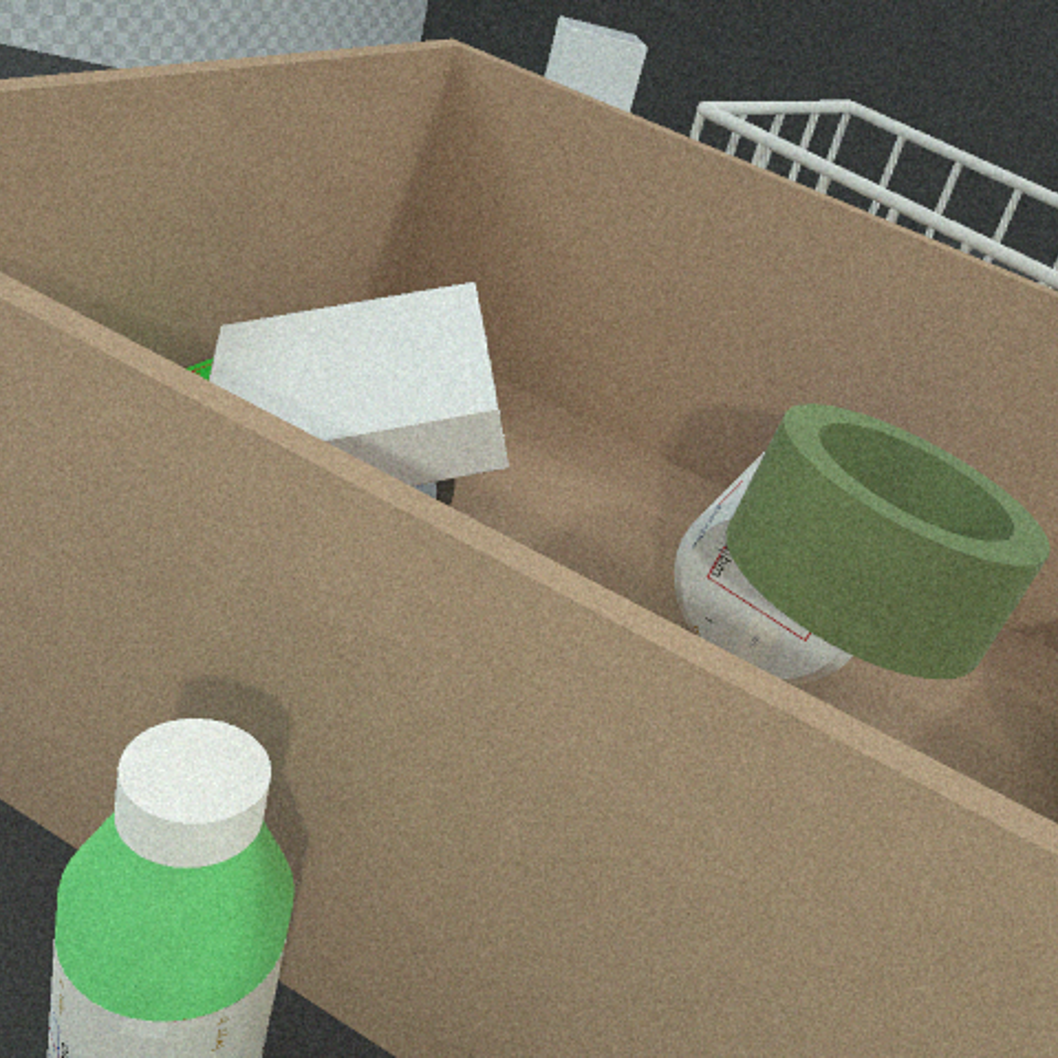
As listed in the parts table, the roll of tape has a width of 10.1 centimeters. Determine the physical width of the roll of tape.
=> 10.1 centimeters
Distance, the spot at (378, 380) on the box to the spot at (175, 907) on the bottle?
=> 24.3 centimeters
